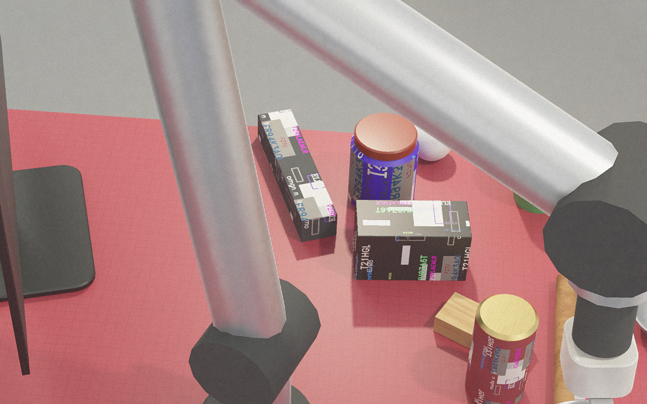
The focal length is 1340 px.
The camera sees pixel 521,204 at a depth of 1.697 m.
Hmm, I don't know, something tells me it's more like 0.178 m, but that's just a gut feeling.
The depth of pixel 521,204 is 1.697 m.
